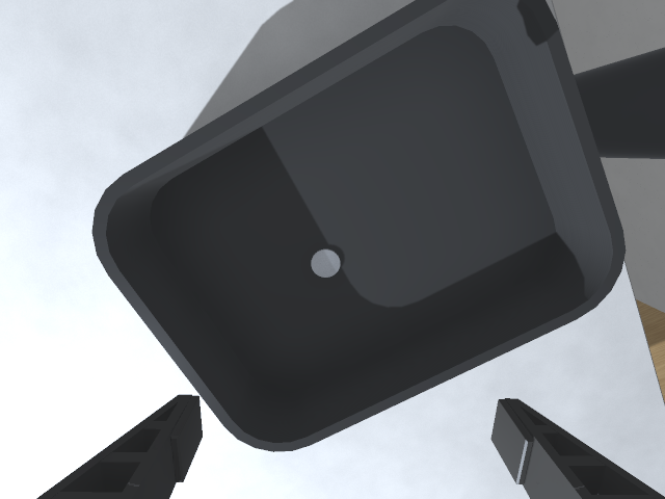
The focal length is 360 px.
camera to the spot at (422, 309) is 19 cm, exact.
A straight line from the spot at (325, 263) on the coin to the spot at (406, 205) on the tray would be 5 cm long.
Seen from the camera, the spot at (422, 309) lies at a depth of 19 cm.
